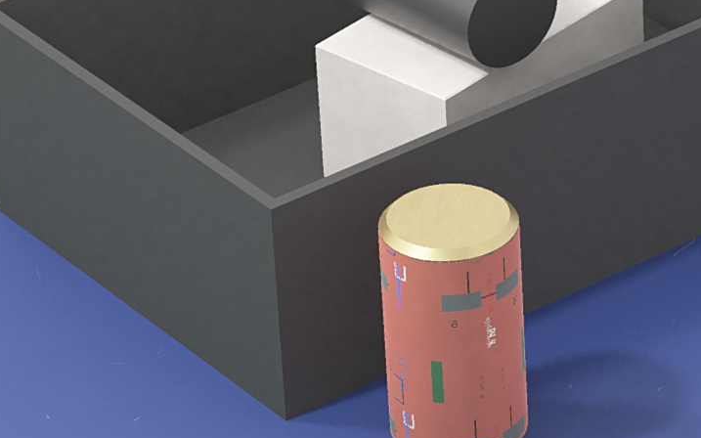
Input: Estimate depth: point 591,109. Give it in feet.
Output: 8.7
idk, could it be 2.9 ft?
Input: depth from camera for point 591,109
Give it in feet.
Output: 8.7
